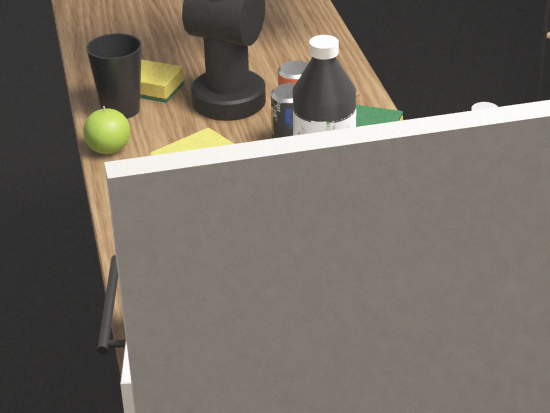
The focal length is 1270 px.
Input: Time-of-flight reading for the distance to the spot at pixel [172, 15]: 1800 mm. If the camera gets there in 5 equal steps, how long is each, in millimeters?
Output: 360 mm
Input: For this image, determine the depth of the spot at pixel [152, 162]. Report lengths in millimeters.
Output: approx. 648 mm
